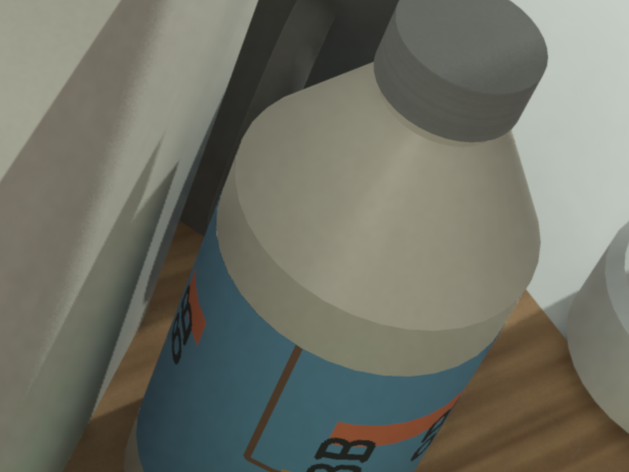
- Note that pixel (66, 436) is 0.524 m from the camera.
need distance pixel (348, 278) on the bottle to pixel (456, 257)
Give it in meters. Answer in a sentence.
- Between pixel (348, 278) on the bottle and pixel (456, 257), the distance is 0.029 m.
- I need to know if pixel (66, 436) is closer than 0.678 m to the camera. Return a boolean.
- true
